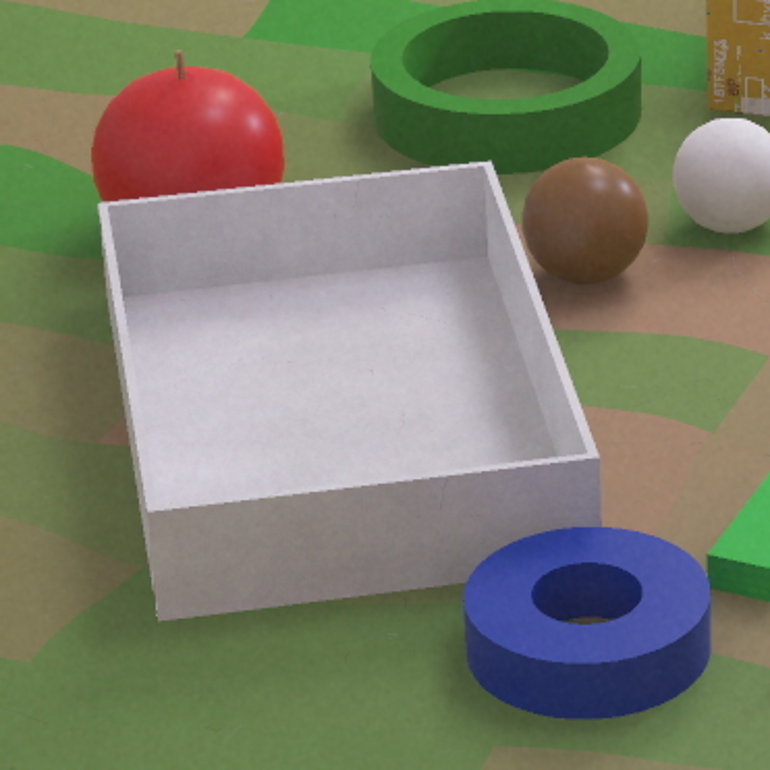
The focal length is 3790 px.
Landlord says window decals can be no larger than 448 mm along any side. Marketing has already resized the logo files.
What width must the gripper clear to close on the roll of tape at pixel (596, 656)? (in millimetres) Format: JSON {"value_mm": 69}
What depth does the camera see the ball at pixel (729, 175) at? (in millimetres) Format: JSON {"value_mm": 1291}
